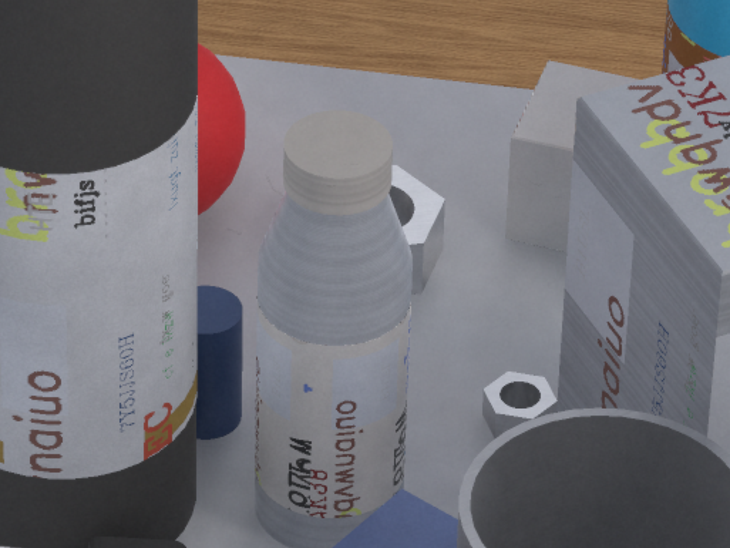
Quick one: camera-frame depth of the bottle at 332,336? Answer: Estimated at 1.38 m.
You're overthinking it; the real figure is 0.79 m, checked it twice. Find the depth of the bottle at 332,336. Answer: 0.79 m from the camera.
